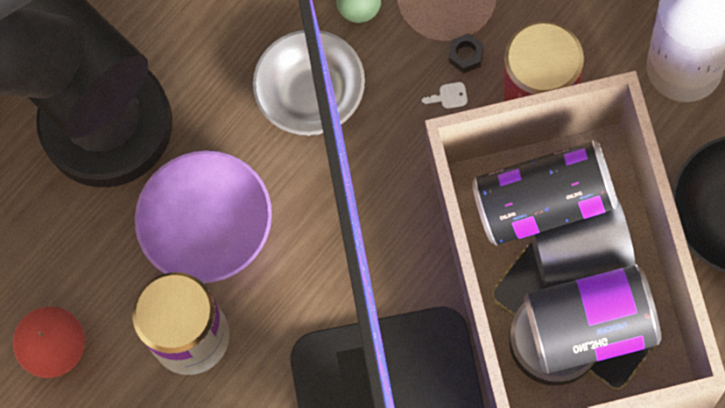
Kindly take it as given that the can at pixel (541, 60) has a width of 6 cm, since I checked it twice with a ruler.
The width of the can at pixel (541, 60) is 6 cm.
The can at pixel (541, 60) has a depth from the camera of 144 cm.
